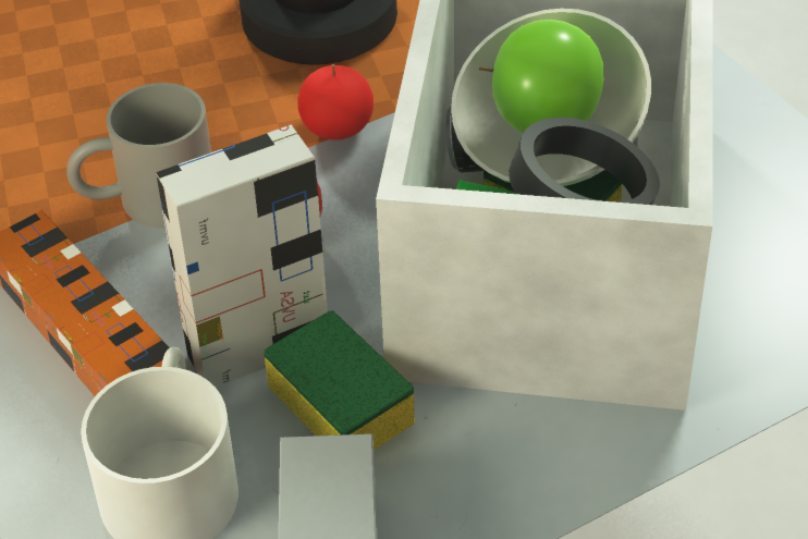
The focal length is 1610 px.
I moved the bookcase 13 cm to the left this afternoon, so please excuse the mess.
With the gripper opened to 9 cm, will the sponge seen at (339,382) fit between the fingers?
Yes.
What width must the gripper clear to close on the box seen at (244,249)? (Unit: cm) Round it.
10
